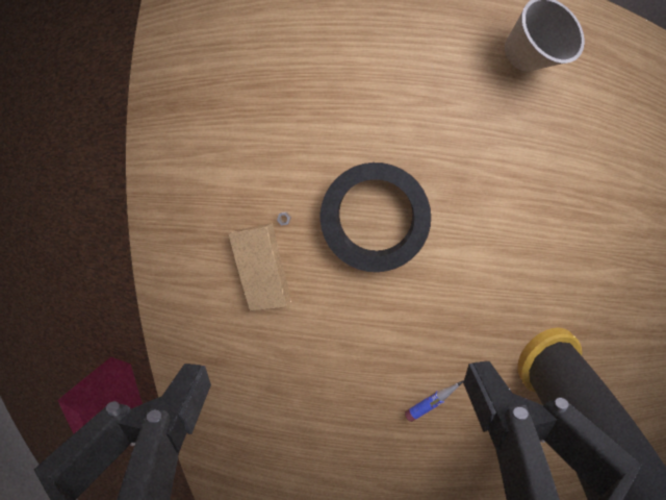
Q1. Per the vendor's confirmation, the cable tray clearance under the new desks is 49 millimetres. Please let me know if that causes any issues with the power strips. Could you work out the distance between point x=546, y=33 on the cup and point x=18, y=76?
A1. 2783 millimetres

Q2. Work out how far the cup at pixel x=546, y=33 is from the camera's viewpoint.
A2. 236 millimetres

